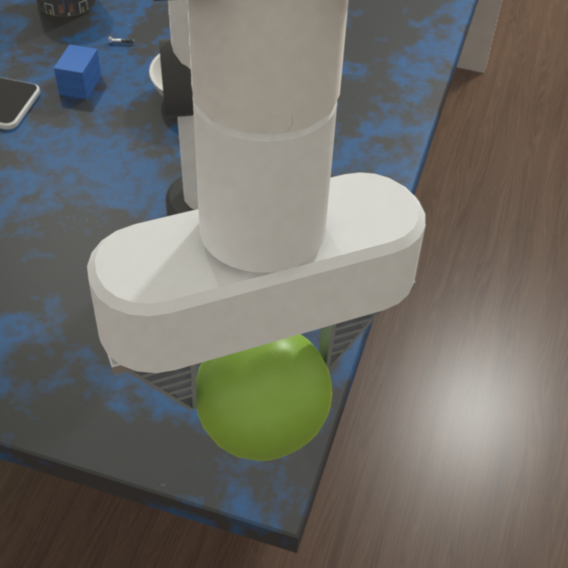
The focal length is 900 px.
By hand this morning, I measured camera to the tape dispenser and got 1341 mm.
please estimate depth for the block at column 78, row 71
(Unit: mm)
Depth: 976 mm.
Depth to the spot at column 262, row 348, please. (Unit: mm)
388 mm.
